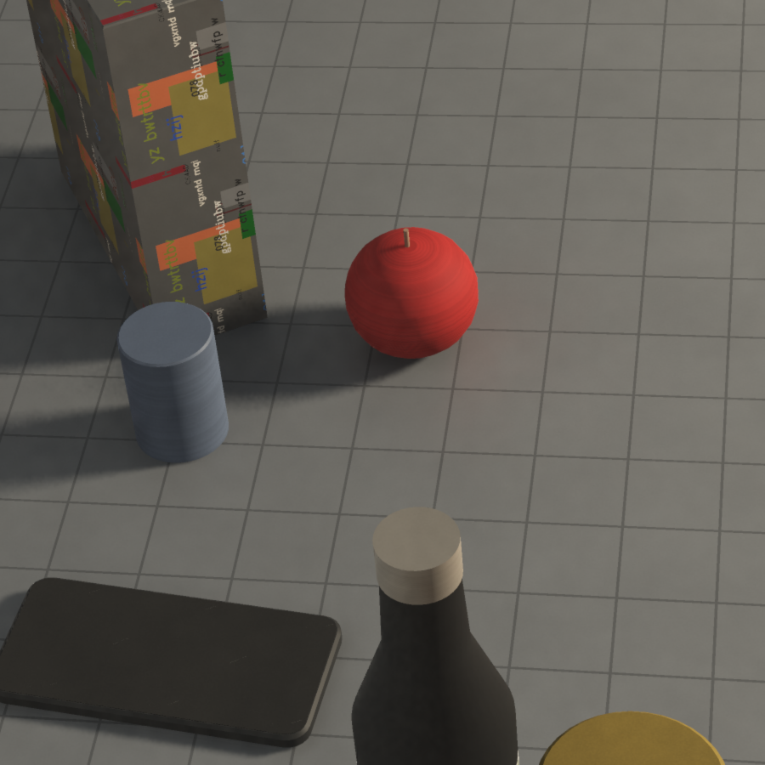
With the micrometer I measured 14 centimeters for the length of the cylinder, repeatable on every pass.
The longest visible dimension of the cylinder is 14 centimeters.
